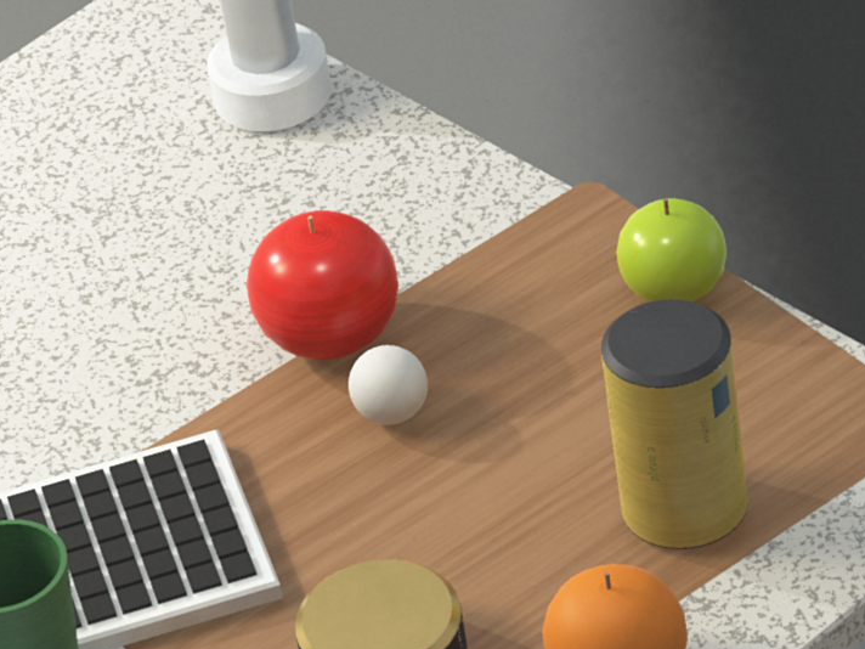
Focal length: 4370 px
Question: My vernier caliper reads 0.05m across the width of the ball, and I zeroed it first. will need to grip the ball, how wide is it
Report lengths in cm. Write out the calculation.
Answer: Actual size ≈ 5.0 cm, as given
So the width is 5.0 cm.
